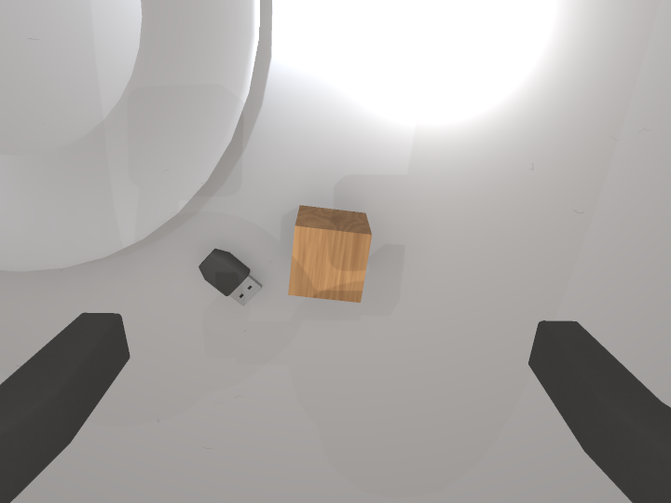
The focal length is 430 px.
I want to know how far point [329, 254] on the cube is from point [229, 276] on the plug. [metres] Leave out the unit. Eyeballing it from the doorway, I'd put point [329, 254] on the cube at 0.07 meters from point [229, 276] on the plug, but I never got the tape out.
0.055
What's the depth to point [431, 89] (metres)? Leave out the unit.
0.18
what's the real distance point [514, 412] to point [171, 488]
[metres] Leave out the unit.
0.209
